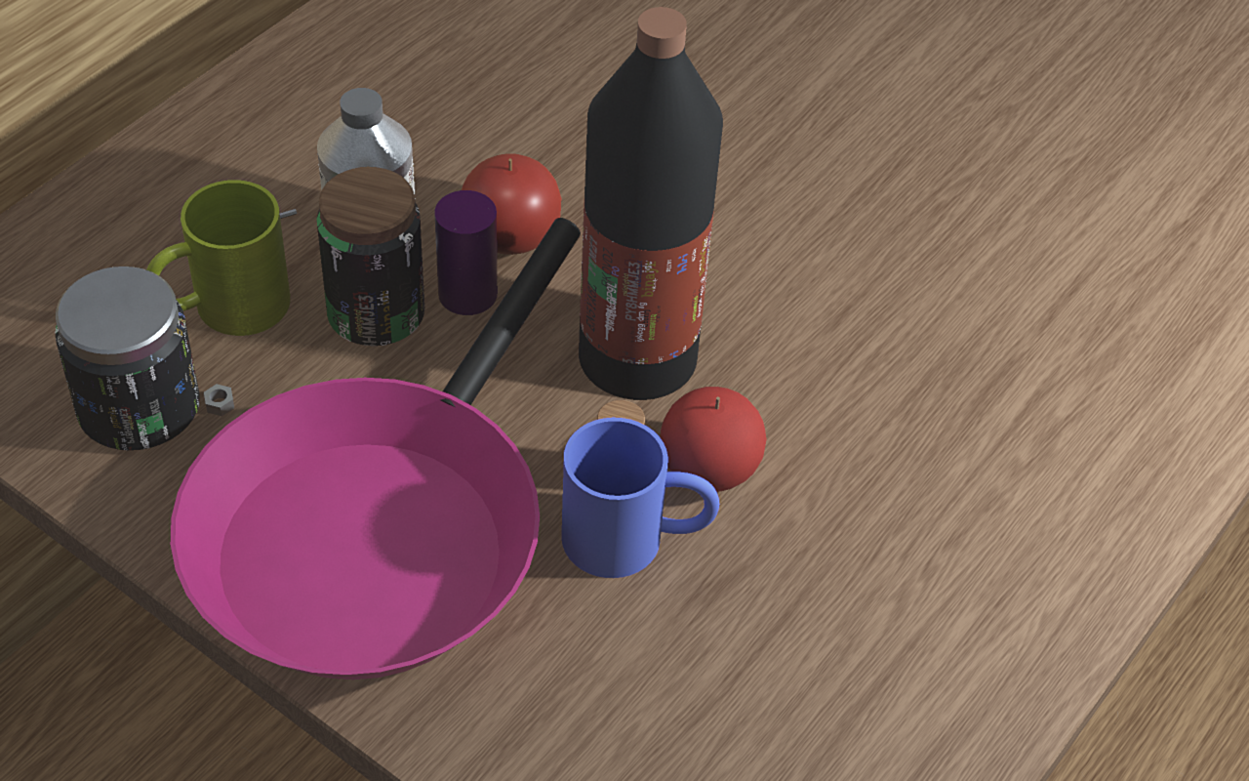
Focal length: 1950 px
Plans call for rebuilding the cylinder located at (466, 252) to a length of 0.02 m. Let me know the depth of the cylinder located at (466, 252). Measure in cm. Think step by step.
Actual size ≈ 9.5 cm
Opposite edges: (465, 190), (467, 314)
Apparent size = √((467 − 465)² + (314 − 190)²) = 124 px
Distance = focal length × actual size ÷ apparent size = 1950 × 9.5 ÷ 124 = 149.4 cm
